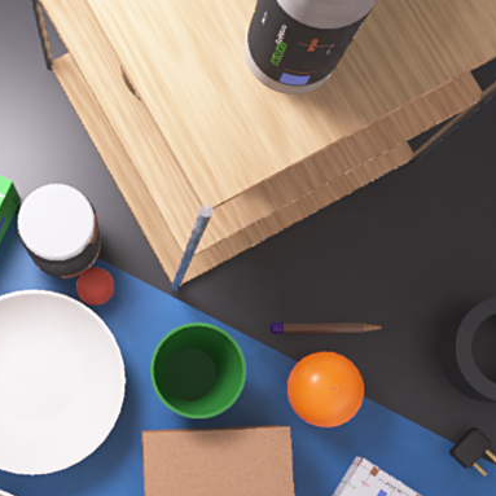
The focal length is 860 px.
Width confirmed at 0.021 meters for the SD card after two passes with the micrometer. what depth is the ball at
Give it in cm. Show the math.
Actual size: about 3.7 cm
Edges: (77, 286), (113, 286)
Size in pixels = 113 - 77 = 36 px
Depth = focal length * actual size / size in pixels = 860 * 3.7 / 36 = 88.4 cm
